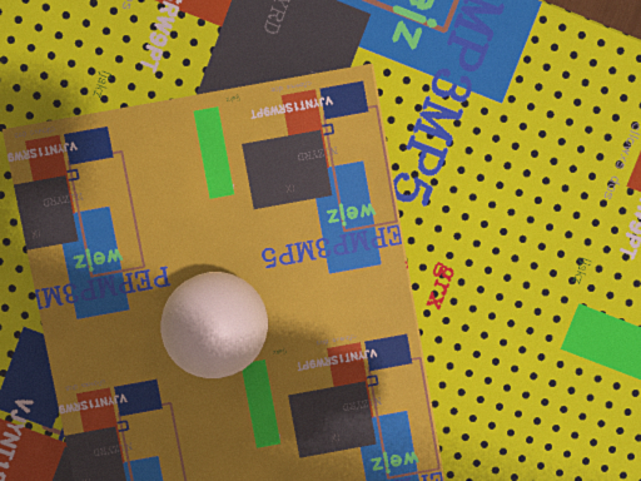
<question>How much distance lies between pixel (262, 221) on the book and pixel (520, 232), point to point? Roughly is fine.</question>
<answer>11 centimeters.</answer>
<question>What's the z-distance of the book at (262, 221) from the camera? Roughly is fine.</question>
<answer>24 centimeters.</answer>
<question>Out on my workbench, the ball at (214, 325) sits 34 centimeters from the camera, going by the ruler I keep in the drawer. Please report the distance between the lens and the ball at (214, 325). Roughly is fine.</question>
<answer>34 centimeters.</answer>
